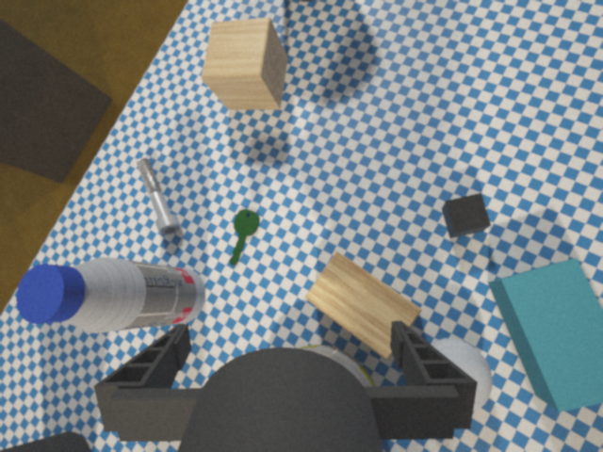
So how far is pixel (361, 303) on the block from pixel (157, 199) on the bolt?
The distance is about 19.5 cm.

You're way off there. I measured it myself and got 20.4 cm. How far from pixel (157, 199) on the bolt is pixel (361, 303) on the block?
20.4 cm

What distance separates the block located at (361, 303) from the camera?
23.7 cm.

